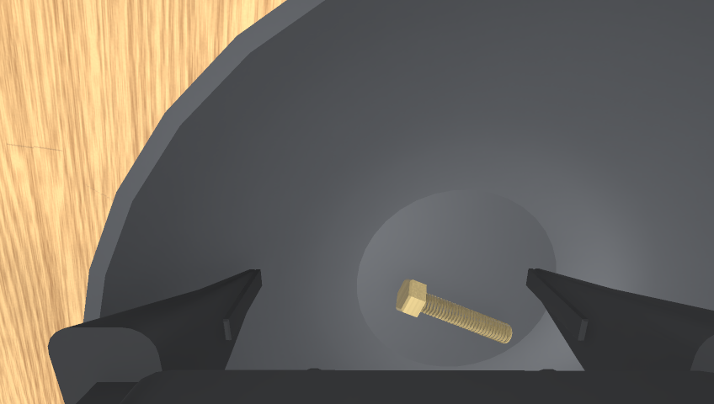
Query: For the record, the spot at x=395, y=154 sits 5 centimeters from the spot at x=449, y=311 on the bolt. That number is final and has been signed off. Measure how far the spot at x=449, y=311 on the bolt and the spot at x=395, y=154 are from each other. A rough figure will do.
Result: 5 centimeters
